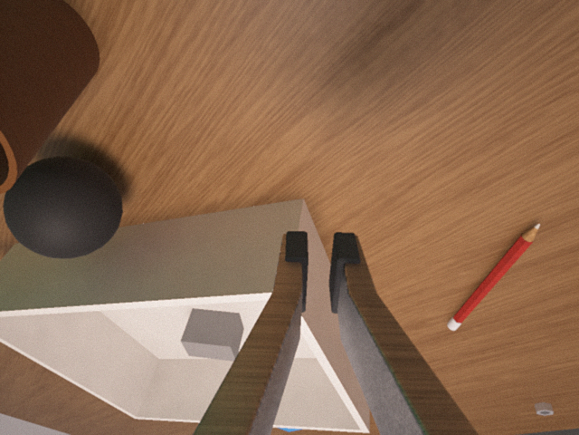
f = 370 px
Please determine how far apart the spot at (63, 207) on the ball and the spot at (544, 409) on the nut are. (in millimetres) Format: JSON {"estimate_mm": 522}
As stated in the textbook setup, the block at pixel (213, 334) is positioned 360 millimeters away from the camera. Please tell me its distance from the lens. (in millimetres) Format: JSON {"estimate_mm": 360}
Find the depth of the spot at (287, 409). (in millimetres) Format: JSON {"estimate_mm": 396}
